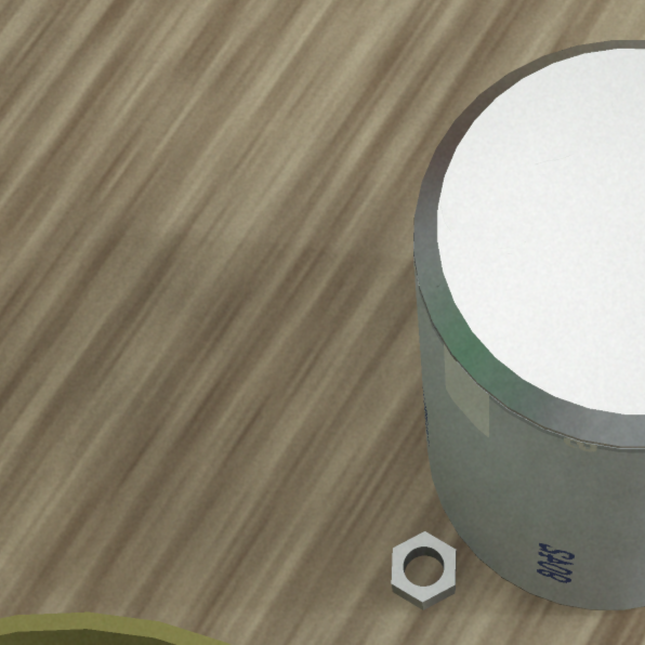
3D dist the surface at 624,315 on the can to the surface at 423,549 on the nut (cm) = 11.1
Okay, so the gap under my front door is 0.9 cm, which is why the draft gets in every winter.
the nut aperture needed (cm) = 1.3
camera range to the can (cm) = 34.8
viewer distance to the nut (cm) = 44.1
